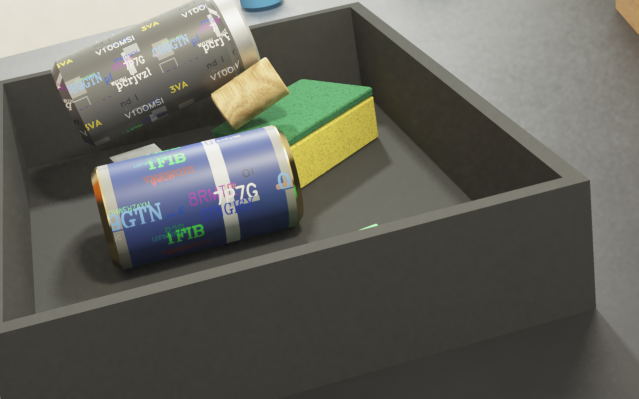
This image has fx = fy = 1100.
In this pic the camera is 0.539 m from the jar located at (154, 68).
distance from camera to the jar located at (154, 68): 0.539 m
